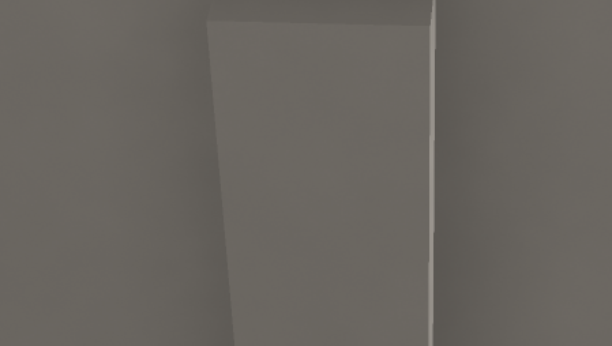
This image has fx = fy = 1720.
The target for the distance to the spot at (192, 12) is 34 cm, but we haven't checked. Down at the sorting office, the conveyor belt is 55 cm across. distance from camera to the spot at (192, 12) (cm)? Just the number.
45.3
